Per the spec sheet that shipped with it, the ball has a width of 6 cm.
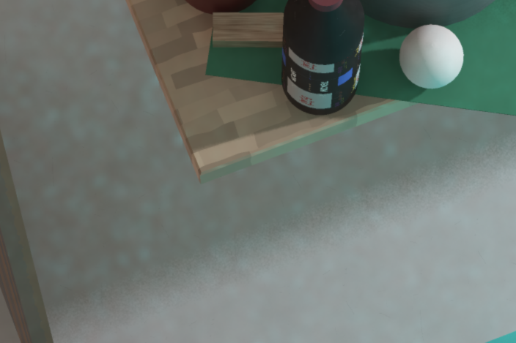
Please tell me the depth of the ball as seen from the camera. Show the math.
True size: about 6.0 cm (given)
Edge pixels: (399, 56), (462, 56)
Apparent size = 462 - 399 = 63 px
Focal length: about 2840 px
Depth = focal length * true size / apparent size = 2840 * 6.0 / 63 = 270.5 cm
